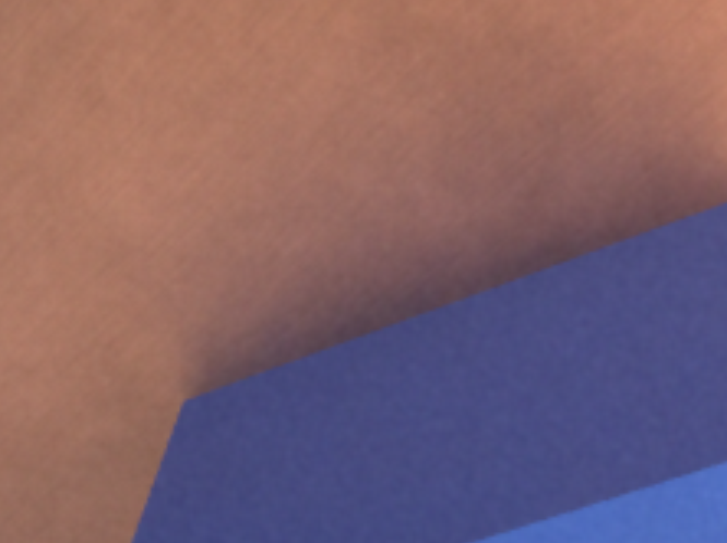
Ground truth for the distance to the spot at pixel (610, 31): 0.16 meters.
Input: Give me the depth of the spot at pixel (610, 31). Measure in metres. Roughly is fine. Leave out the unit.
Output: 0.16
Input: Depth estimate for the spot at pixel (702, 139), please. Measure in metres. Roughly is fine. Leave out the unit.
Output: 0.17
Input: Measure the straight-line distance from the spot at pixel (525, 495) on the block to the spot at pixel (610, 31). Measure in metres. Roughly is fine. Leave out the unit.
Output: 0.08
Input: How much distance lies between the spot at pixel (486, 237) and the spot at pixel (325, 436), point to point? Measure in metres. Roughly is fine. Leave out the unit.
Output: 0.05
